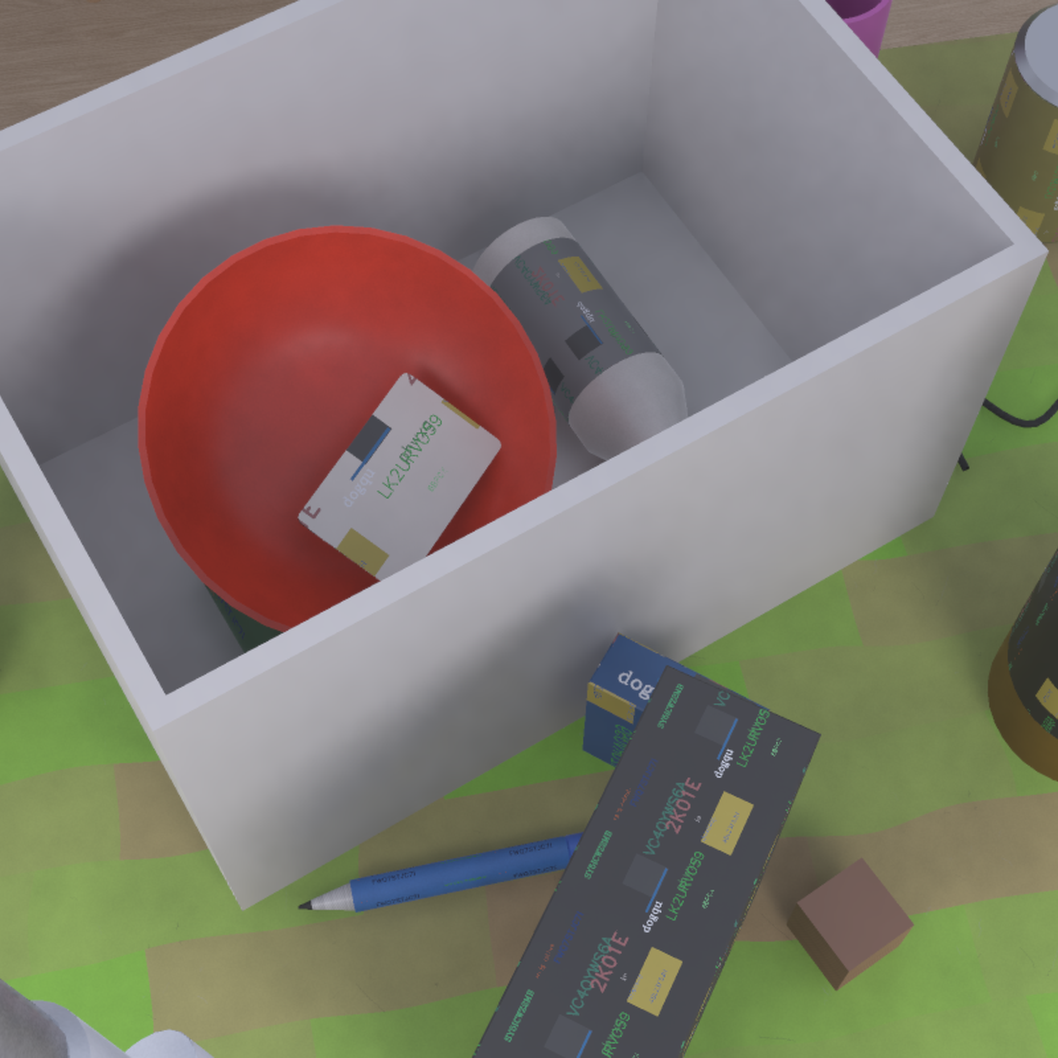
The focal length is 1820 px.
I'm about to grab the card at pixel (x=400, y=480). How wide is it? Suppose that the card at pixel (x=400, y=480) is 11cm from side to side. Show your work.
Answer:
True span = 11.0 cm (as stated)
So the width is 11.0 cm.
